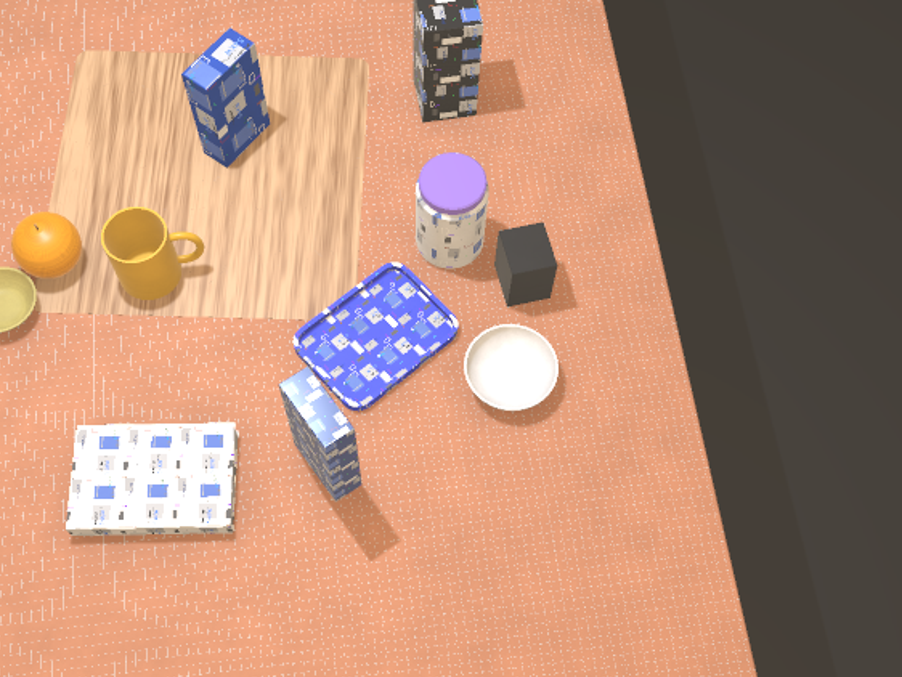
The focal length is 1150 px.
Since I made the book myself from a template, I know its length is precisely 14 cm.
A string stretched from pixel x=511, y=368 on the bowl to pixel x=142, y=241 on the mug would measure 37 cm.
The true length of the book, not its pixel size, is 14 cm.
